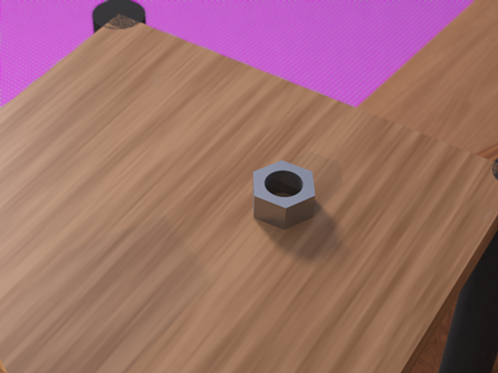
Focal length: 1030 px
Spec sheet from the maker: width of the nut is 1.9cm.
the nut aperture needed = 1.9cm
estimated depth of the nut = 32.8cm
